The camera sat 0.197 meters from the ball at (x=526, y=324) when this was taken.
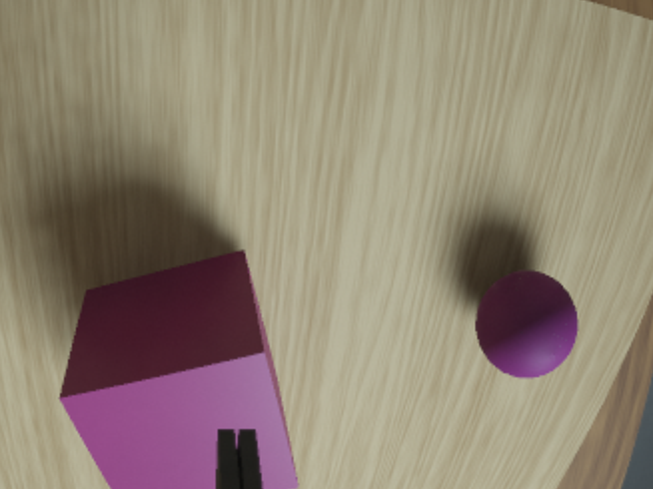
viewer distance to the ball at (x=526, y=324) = 0.197 meters
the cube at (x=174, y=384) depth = 0.148 meters
